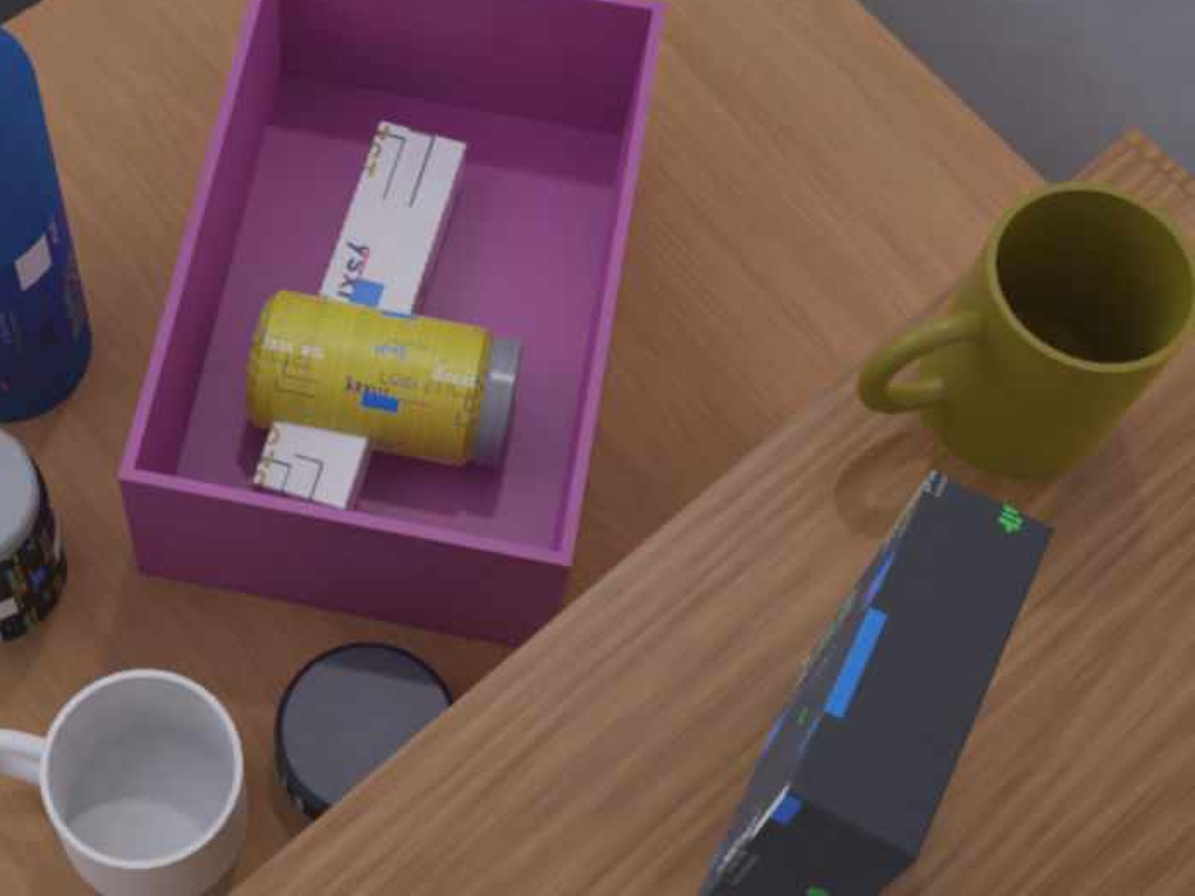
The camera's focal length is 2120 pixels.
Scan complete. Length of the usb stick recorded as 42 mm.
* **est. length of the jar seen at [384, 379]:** 126 mm
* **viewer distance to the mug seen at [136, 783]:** 983 mm
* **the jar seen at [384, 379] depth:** 1006 mm
